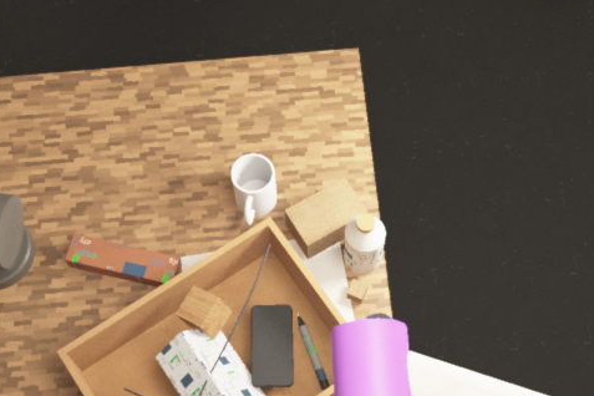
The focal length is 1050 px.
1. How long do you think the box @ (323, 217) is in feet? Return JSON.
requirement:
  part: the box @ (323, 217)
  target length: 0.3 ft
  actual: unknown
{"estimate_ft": 0.4}
